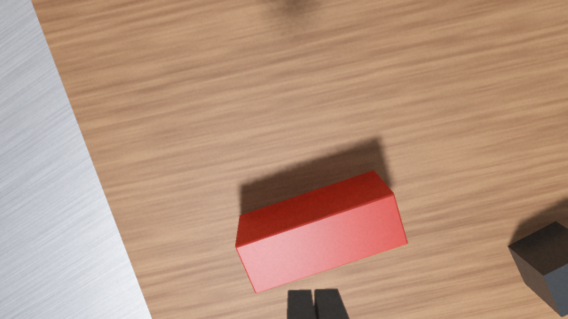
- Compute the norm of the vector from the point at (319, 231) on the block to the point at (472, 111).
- Straight line: 12.8 cm.
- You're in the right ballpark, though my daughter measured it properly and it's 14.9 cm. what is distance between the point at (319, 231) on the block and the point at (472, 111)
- I get 14.9 cm.
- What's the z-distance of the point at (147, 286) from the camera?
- Depth: 31.7 cm.
